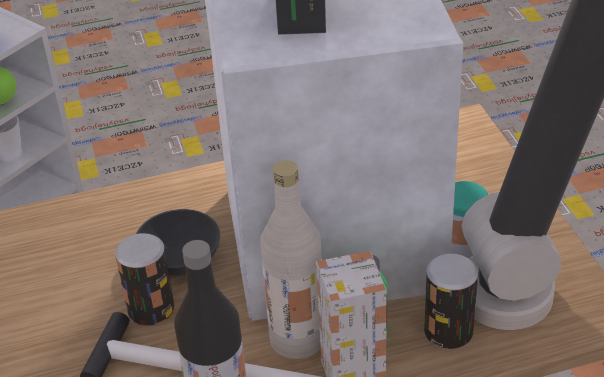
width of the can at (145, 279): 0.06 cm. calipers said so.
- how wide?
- Roughly 0.06 metres. The 0.06 cm figure must have the wrong number or unit.
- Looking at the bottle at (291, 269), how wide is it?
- 0.07 metres
